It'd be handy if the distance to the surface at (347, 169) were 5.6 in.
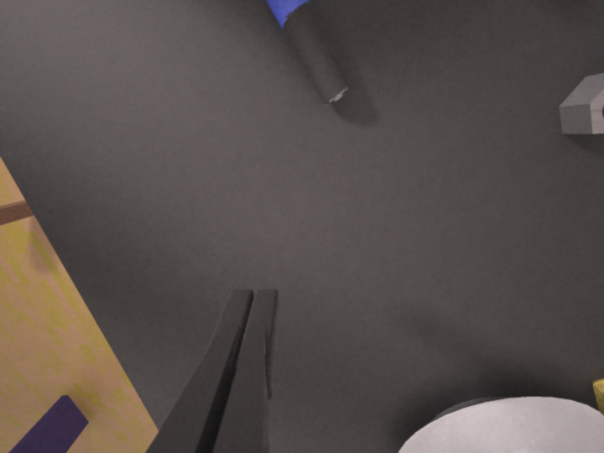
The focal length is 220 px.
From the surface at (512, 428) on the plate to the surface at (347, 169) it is 12.2 in.
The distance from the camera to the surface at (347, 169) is 4.9 in.
